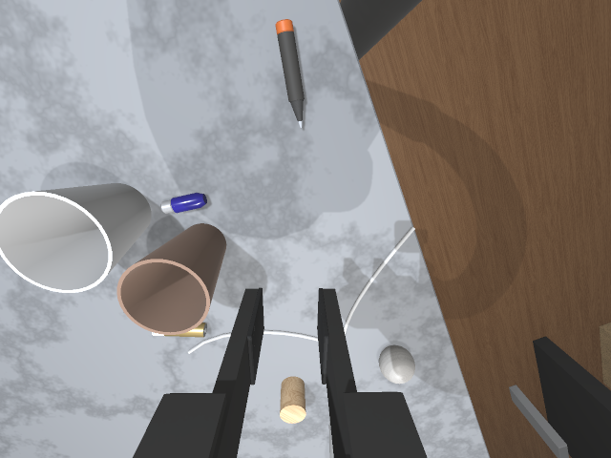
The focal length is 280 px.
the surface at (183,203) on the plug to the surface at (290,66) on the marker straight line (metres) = 0.177
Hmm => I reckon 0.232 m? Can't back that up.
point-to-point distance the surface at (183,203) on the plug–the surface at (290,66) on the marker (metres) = 0.177
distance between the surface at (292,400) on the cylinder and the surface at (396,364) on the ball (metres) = 0.15
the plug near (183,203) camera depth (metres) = 0.301
